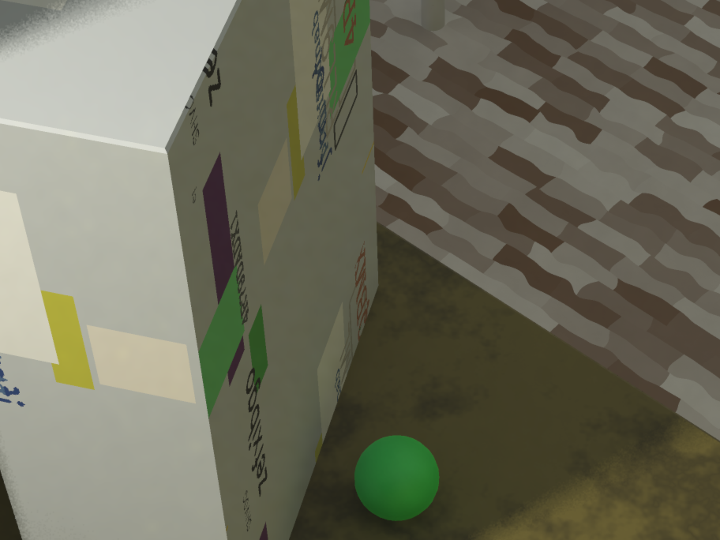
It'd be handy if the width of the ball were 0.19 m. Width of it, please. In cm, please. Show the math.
Distance from the camera ~ 57.4 cm
Endpoints: (354, 478), (438, 478)
Apparent size = 438 - 354 = 84 px
Focal length ~ 1800 px
True size = distance from the camera * apparent size / focal length = 57.4 * 84 / 1800 = 2.7 cm
